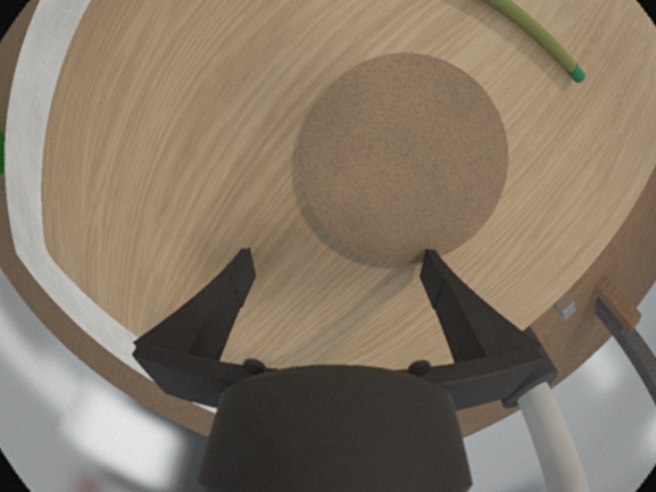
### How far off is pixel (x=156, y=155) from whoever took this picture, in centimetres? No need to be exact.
9 cm

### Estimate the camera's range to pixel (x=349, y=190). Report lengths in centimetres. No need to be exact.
9 cm

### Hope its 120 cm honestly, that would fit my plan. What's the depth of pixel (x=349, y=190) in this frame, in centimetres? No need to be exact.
9 cm

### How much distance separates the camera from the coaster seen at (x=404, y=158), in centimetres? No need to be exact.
9 cm

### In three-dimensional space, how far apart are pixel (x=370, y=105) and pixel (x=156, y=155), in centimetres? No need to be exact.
10 cm

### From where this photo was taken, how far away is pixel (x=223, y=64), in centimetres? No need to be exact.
7 cm

